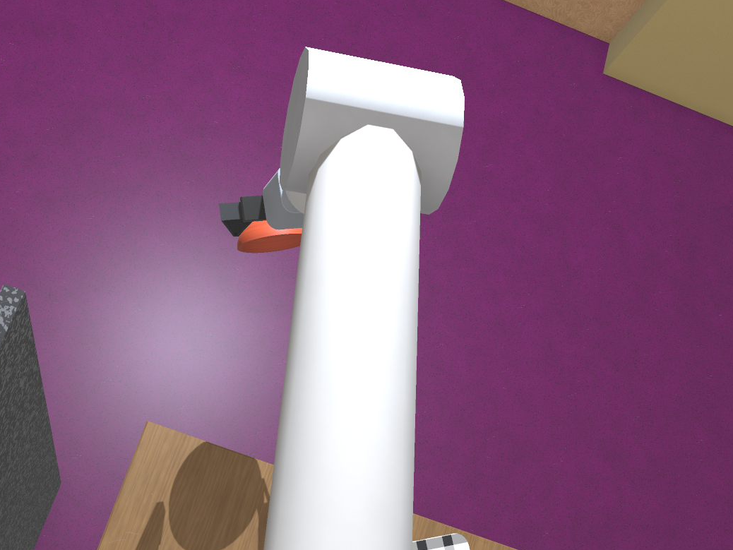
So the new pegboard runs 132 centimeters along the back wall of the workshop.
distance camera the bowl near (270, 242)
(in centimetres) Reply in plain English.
The distance between the lens and the bowl near (270, 242) is 107.4 centimeters.
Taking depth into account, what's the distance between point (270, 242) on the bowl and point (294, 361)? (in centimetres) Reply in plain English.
Between point (270, 242) on the bowl and point (294, 361), the distance is 48 centimeters.
